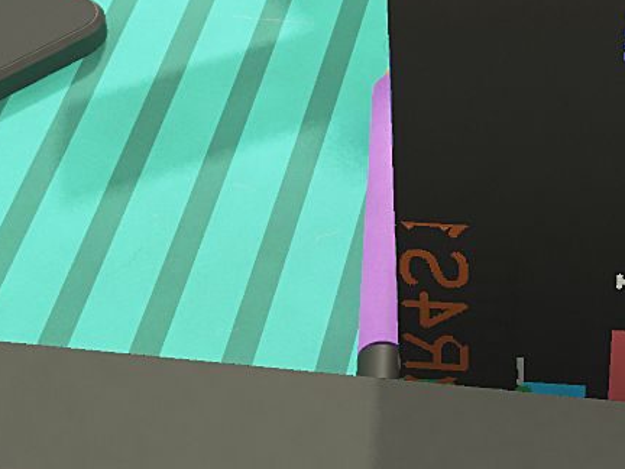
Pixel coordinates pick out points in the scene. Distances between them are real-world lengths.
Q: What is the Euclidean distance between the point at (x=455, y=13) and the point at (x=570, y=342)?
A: 5.7 centimetres
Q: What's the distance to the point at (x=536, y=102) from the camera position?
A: 25.7 centimetres
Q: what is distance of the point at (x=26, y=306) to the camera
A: 42.7 centimetres
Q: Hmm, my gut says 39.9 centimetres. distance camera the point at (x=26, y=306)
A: 42.7 centimetres
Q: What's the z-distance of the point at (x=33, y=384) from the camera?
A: 23.7 centimetres
